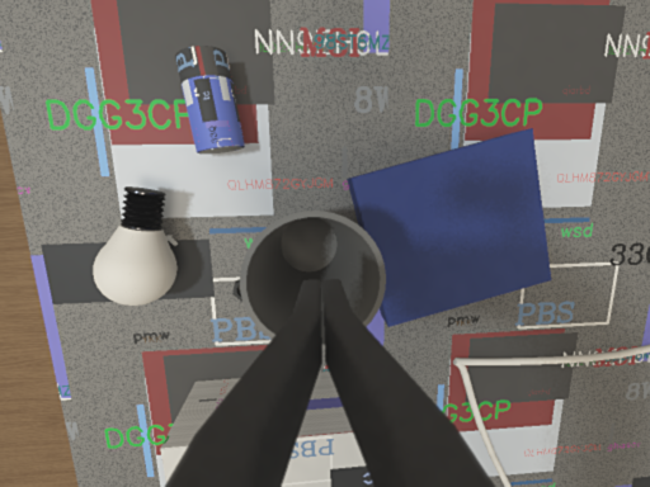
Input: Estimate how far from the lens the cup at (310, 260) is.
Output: ~10 inches
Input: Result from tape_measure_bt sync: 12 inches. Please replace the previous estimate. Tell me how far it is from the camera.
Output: 12 inches
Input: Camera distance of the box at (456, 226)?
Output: ~11.1 inches
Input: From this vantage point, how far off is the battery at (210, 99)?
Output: ~9.4 inches
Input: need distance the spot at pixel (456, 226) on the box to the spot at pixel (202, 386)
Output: ~11.4 inches
